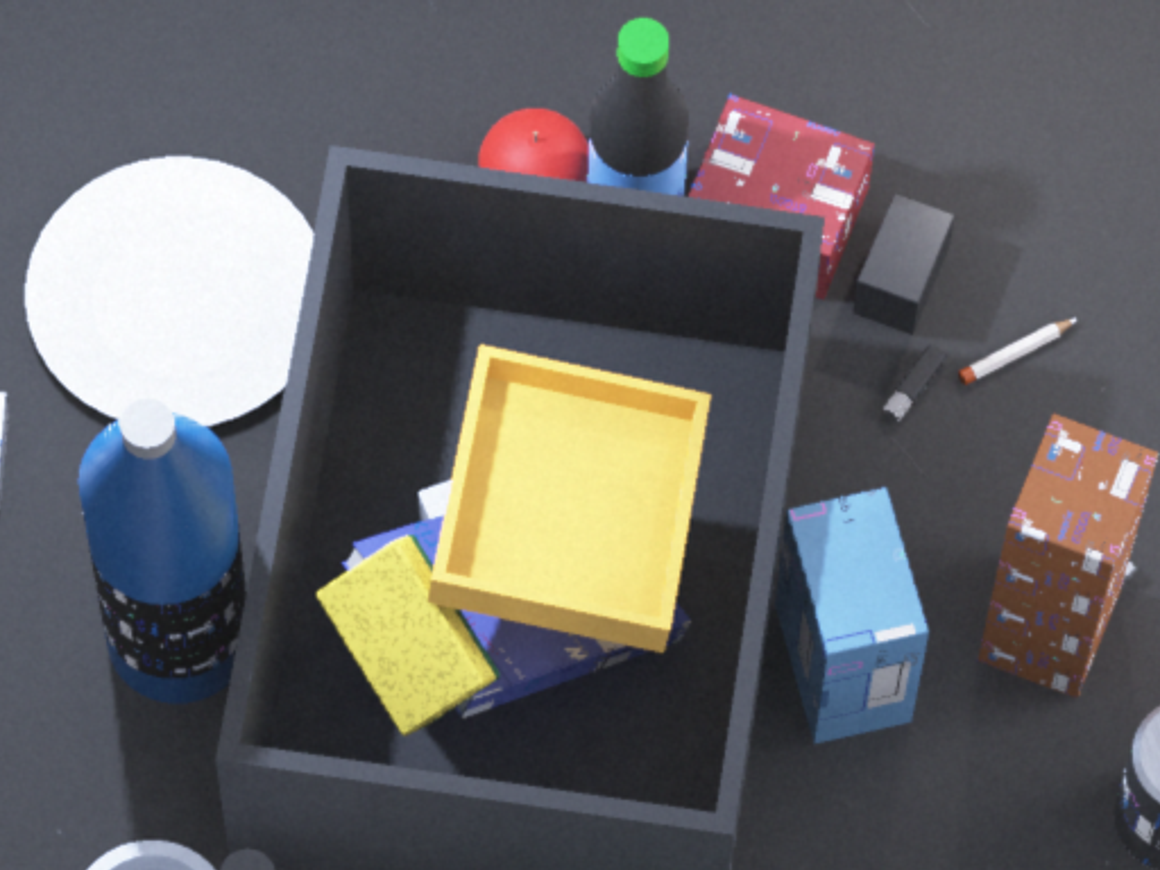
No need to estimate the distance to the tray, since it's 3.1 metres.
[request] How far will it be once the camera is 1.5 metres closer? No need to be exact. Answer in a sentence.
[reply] It works out to 1.6 metres.
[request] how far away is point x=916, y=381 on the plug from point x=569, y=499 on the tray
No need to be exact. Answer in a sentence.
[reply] The distance from point x=569, y=499 on the tray to point x=916, y=381 on the plug is 0.3 metres.
